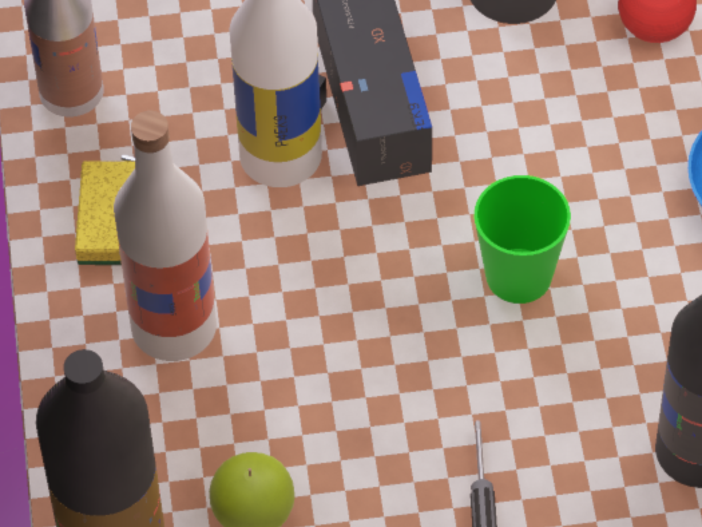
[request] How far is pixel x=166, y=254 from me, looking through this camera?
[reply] about 251 centimeters
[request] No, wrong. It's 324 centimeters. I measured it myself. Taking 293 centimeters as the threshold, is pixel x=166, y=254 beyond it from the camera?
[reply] yes
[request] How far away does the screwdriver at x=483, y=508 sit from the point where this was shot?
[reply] about 328 centimeters
